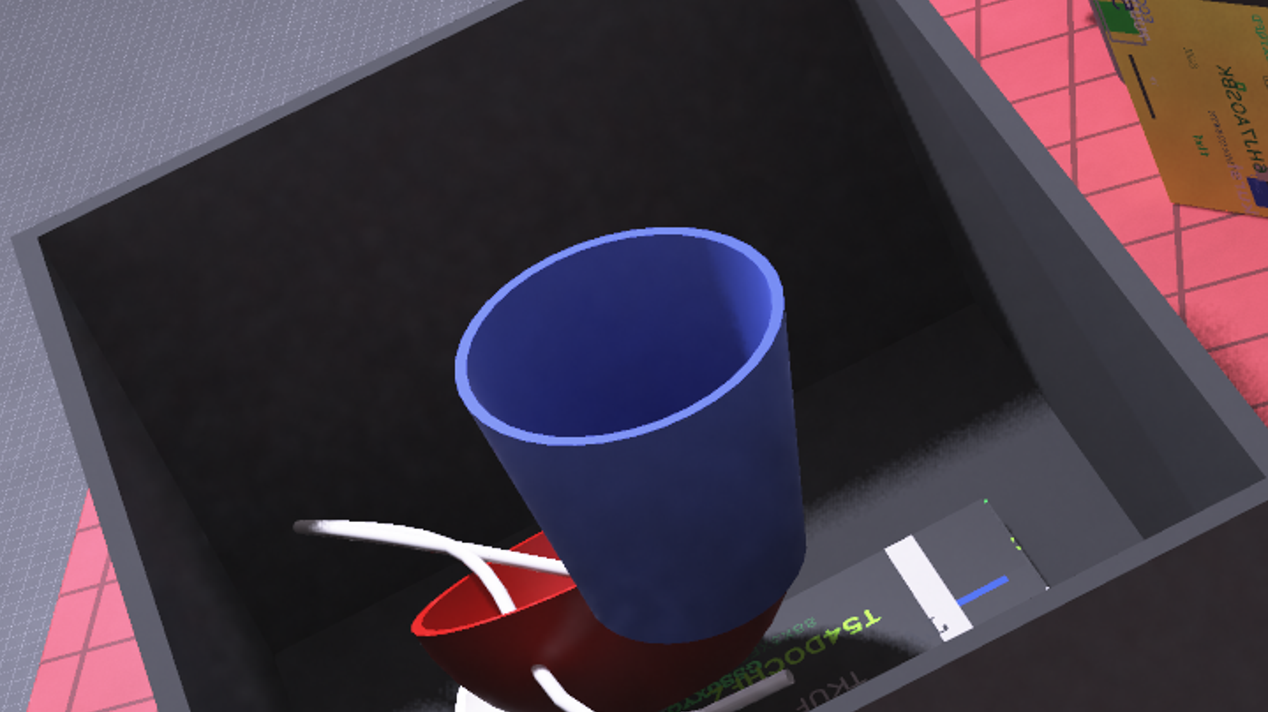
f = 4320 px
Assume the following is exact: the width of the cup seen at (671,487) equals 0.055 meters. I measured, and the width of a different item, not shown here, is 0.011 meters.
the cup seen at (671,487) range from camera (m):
0.772
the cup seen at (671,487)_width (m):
0.055
